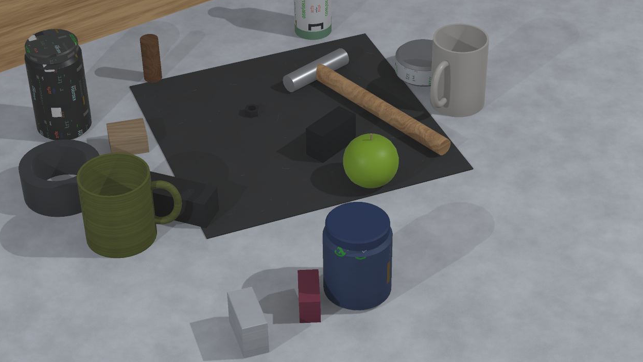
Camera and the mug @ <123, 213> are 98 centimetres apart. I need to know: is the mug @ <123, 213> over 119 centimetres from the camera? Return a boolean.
false
